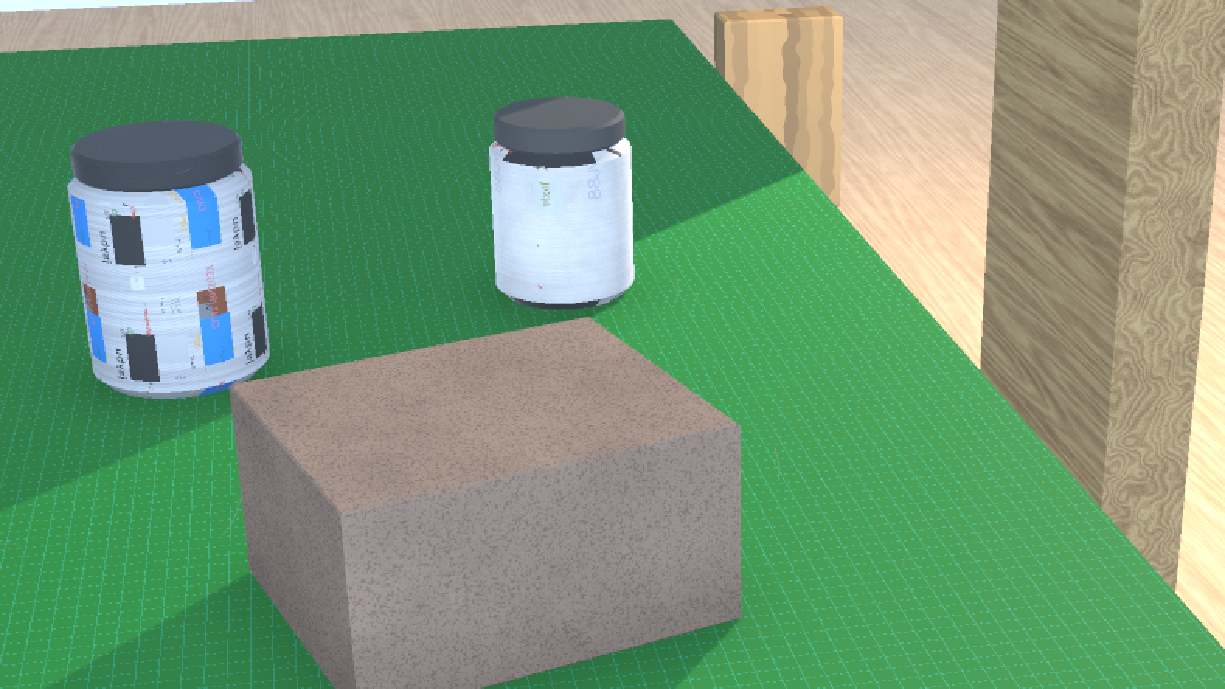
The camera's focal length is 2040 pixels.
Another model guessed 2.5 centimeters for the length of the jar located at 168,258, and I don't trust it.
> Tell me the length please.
~14.1 centimeters.
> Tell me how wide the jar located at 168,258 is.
~8.7 centimeters.
